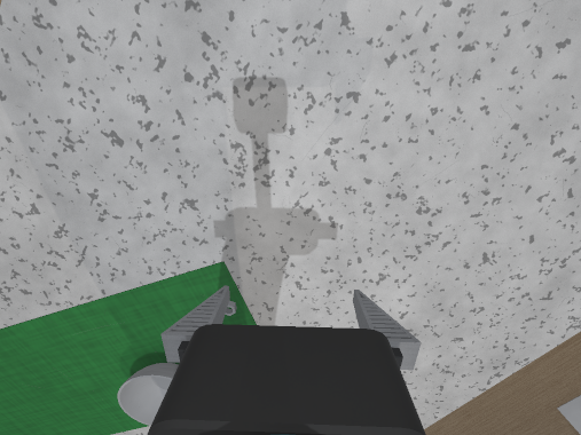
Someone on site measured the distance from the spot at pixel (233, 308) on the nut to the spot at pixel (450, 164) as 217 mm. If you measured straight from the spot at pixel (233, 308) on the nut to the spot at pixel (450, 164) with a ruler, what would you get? 217 mm.
